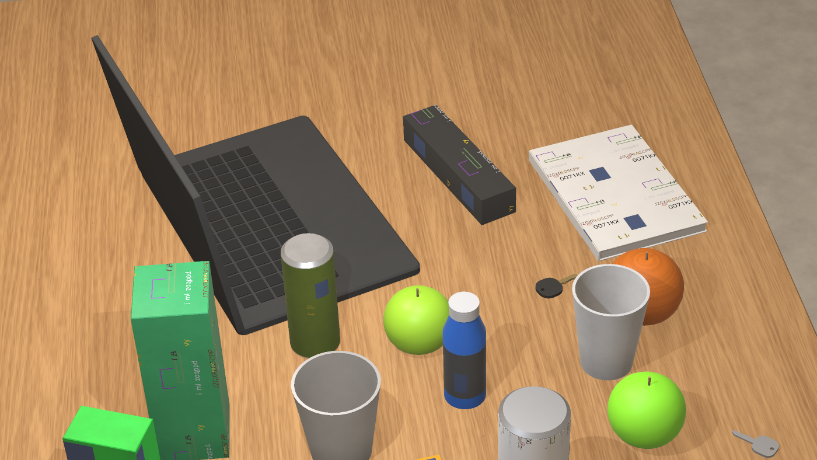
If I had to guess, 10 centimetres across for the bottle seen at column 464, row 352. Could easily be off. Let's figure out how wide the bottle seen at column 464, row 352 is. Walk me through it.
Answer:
Depth: about 167.0 cm
Edges: (443, 350), (485, 350)
Size in pixels = 485 - 443 = 42 px
Focal length: about 1700 px
Real size = depth * size in pixels / focal length = 167.0 * 42 / 1700 = 4.1 cm
